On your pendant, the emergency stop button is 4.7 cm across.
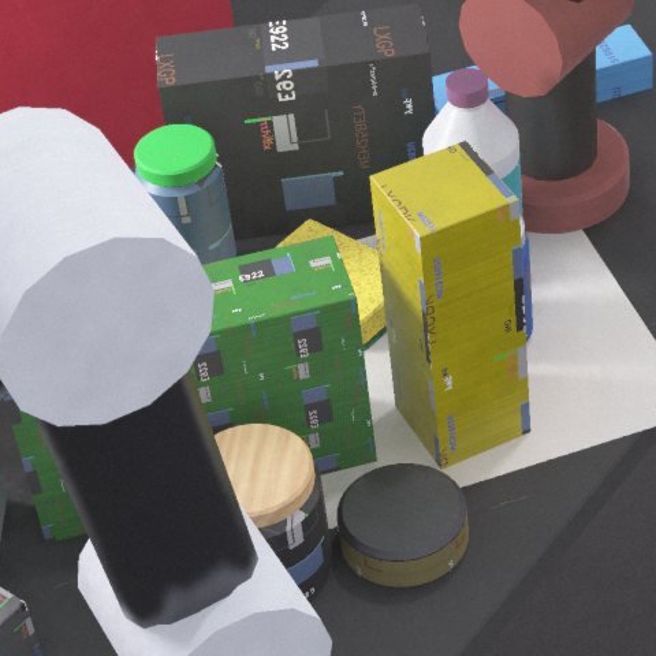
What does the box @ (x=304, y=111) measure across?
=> 17 cm
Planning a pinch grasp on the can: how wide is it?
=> 8 cm
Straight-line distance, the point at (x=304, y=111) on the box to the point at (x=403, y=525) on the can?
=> 36 cm
